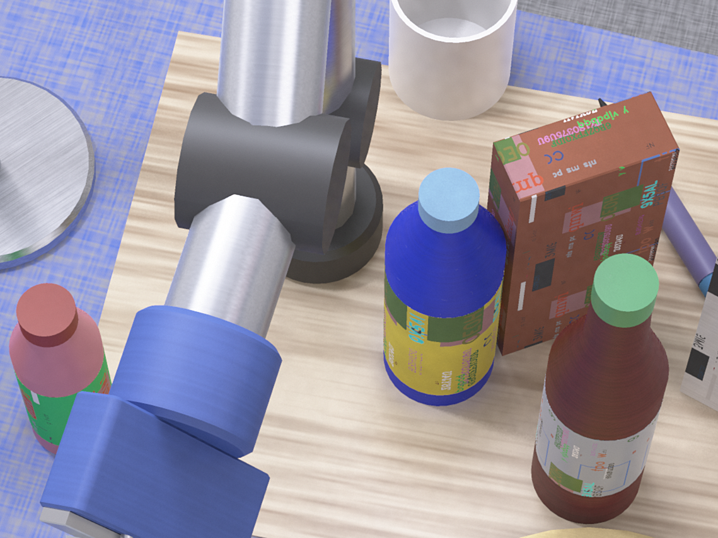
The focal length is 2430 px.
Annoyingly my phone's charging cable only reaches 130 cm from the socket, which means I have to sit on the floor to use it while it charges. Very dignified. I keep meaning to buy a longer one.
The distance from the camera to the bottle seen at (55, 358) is 124 cm.
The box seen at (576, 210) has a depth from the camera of 123 cm.
